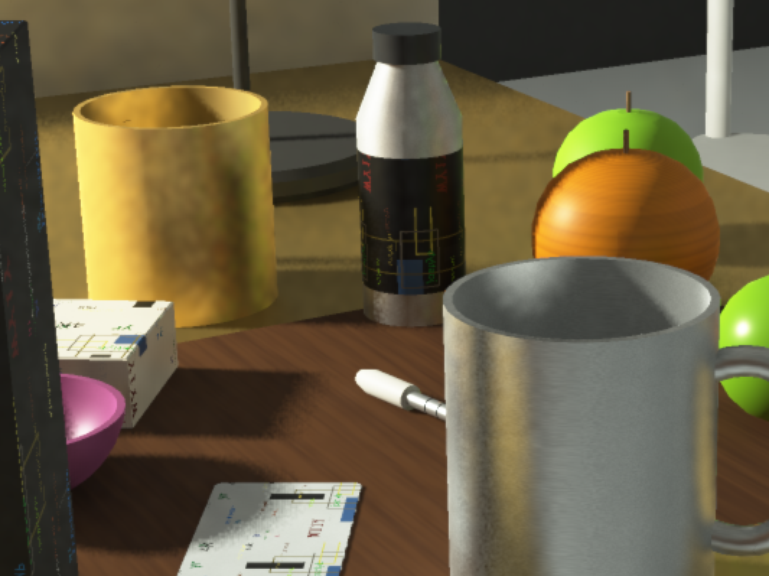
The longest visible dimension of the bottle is 13 centimeters.
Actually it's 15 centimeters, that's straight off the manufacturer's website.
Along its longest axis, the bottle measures 15 centimeters.
